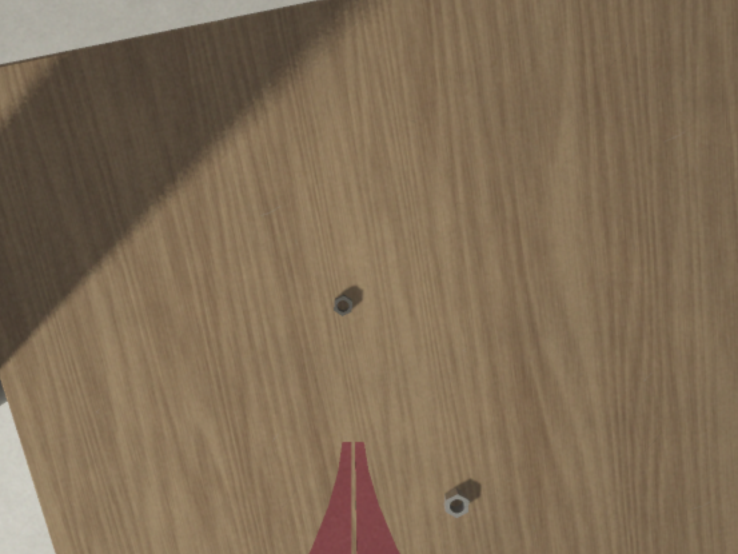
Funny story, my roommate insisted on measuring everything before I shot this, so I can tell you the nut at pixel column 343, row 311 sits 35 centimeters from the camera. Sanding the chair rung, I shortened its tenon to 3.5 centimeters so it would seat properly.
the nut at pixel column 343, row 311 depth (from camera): 35 centimeters
